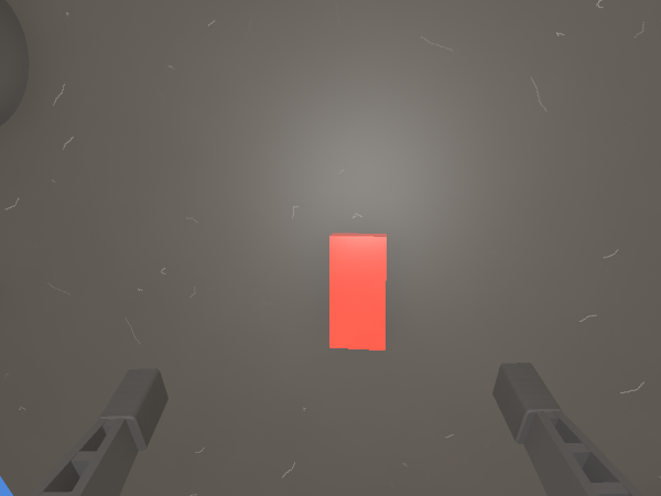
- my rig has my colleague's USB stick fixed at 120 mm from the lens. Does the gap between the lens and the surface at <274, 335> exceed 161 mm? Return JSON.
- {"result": true}
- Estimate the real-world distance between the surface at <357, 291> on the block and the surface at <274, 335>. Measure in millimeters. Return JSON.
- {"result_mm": 62}
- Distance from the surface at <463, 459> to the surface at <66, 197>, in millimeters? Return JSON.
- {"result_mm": 284}
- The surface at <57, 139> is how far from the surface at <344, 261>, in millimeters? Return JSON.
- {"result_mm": 187}
